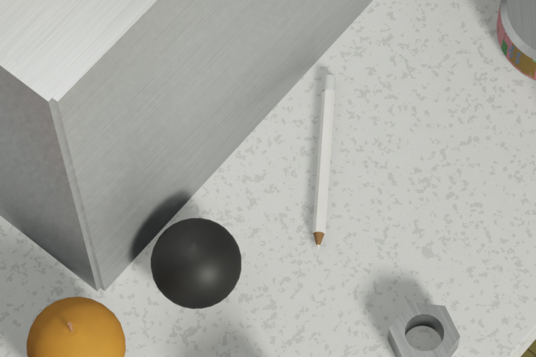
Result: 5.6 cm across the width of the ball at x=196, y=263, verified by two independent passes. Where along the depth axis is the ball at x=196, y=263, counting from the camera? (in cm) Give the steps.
Actual size ≈ 5.6 cm (as stated)
Endpoints: (150, 263), (241, 263)
Size in pixels = 241 − 150 = 91 px
Focal length ≈ 1930 px
Depth = focal length × actual size ÷ size in pixels = 1930 × 5.6 ÷ 91 = 118.8 cm
